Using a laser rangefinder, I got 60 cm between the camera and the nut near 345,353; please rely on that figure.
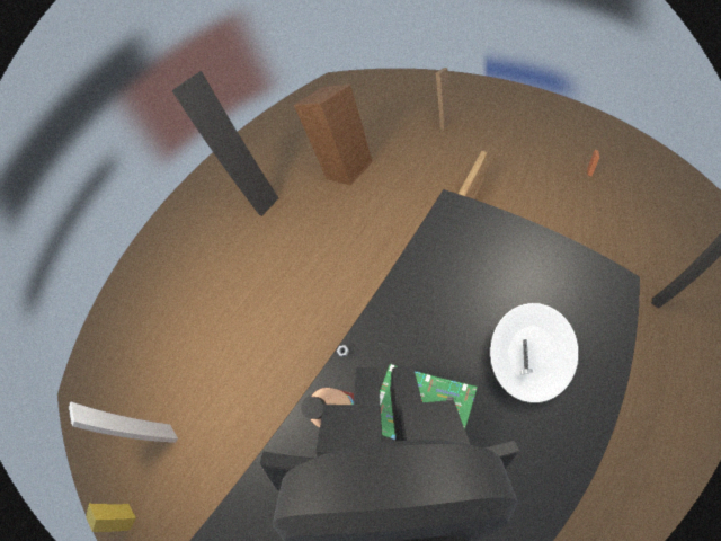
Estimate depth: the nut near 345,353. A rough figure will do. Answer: Depth: 60 cm.
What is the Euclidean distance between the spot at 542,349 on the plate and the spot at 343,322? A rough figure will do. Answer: Straight line: 147 cm.
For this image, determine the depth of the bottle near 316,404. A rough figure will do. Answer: 35 cm from the camera.
